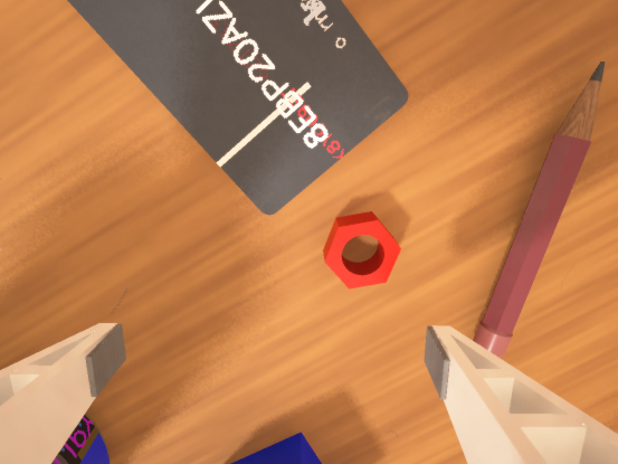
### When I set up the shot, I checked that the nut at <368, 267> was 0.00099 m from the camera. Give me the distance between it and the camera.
Roughly 0.12 m. The 0.00099 m figure must have the wrong number or unit.

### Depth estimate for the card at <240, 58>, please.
Roughly 0.11 m

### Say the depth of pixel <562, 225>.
Roughly 0.13 m

